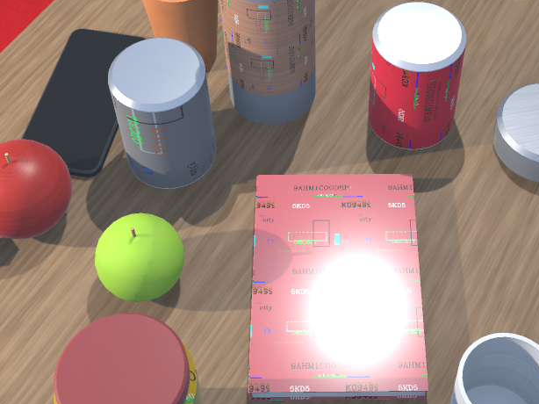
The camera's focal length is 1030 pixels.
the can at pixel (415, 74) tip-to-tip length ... 12.6 cm
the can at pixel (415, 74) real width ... 7.1 cm
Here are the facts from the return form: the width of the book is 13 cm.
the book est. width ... 13 cm
